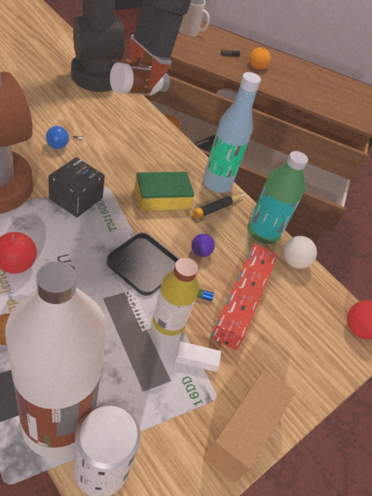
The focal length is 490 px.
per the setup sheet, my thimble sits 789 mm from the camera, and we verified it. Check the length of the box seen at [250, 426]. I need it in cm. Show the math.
Depth ≈ 62.0 cm
Edges: (221, 471), (281, 381)
Span in pixels = √((281 − 221)² + (471 − 381)²) = 108 px
Real span = depth × span in pixels / focal length = 62.0 × 108 / 490 = 13.7 cm
